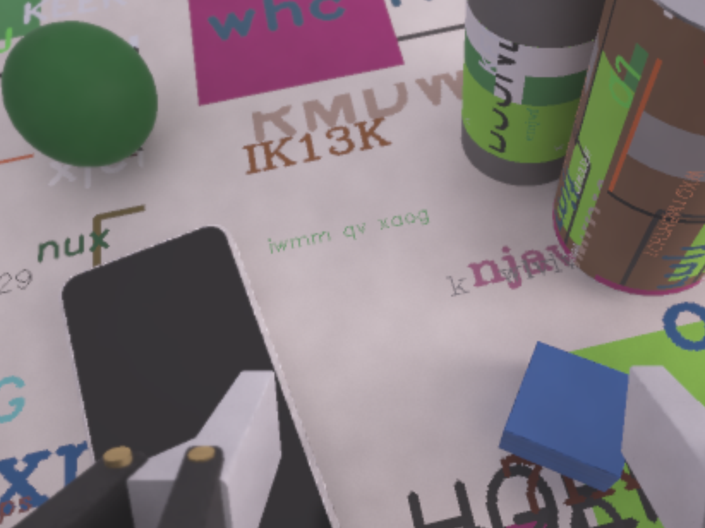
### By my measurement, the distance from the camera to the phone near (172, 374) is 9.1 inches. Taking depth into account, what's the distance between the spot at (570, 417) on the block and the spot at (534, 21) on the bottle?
4.7 inches

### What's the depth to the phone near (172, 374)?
9.1 inches

